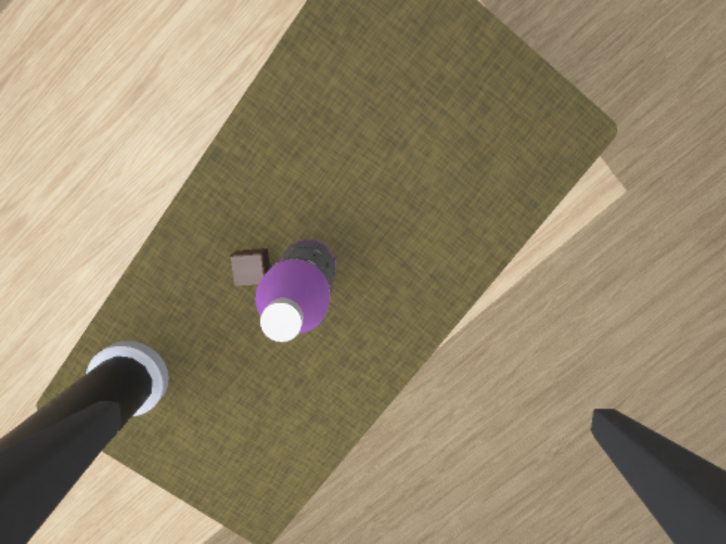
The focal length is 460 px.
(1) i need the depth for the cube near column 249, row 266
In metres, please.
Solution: 0.499 m
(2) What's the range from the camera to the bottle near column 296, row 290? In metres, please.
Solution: 0.368 m
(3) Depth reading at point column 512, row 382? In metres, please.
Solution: 1.454 m
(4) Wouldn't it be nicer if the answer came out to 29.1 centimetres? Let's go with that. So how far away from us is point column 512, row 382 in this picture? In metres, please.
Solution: 1.454 m
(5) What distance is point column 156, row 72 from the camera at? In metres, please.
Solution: 0.488 m
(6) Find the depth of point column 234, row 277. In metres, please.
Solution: 0.501 m
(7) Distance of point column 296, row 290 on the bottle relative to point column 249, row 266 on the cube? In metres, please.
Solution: 0.15 m
